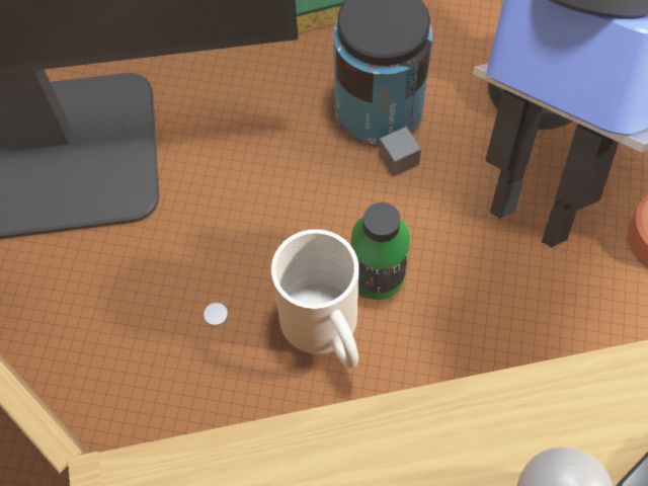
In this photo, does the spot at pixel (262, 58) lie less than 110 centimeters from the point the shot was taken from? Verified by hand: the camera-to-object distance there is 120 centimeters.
No.
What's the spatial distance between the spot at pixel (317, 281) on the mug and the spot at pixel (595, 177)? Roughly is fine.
43 centimeters.
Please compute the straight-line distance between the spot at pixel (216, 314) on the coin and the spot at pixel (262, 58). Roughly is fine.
35 centimeters.
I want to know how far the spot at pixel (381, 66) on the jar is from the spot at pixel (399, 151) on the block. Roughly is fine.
12 centimeters.
